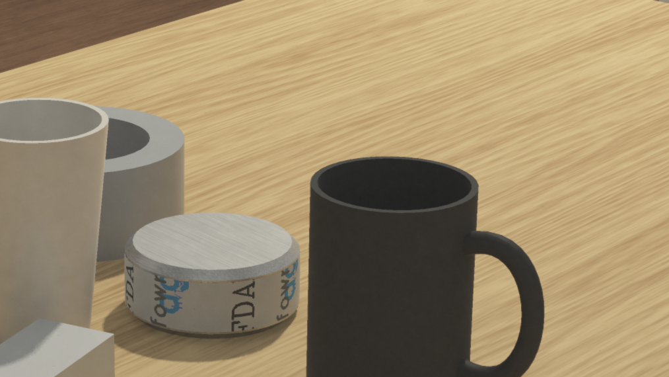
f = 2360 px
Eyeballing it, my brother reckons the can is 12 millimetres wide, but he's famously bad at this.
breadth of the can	83 millimetres
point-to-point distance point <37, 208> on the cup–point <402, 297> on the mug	180 millimetres
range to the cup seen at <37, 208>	1063 millimetres
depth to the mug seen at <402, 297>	990 millimetres
